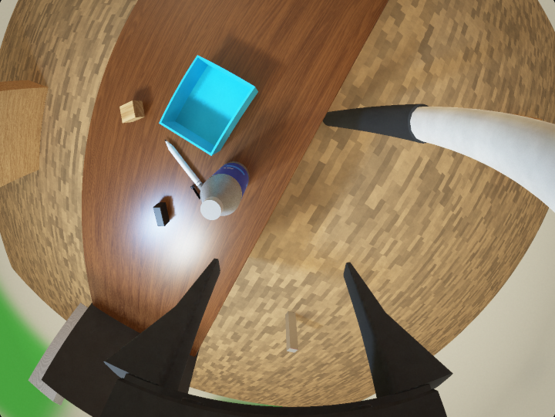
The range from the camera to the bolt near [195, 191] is 446 mm.
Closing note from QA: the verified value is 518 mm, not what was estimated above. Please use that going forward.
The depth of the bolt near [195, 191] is 518 mm.
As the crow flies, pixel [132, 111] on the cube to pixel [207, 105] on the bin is 192 mm.
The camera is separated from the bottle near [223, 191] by 355 mm.
